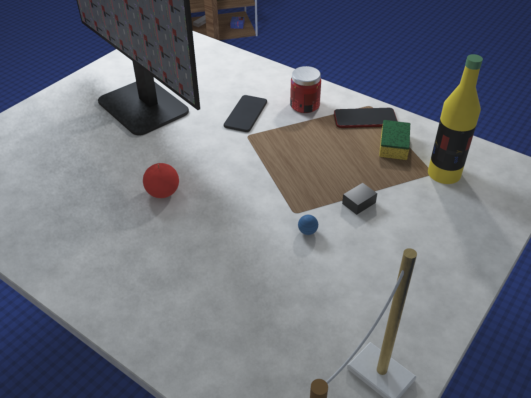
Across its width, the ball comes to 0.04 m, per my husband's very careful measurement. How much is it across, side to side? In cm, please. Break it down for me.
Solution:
Physical span = 4.0 cm (as stated)
No estimate is needed, so the answer is 4.0 cm.
